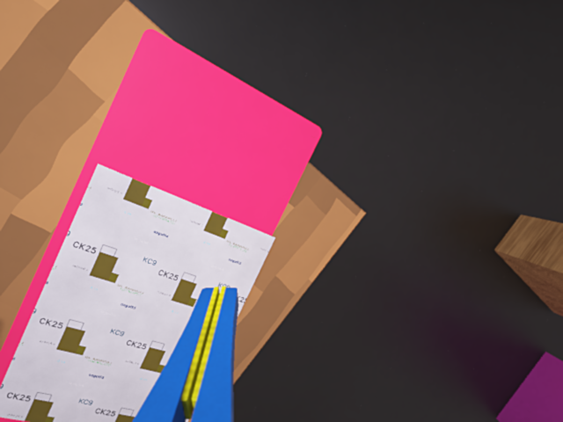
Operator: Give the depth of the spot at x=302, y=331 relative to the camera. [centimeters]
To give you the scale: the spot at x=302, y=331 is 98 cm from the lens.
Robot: 98 cm
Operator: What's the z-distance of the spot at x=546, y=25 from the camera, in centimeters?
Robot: ~101.7 cm
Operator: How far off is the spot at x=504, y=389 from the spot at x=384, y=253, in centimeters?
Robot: ~84.2 cm
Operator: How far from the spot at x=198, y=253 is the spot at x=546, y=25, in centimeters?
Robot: ~130.3 cm
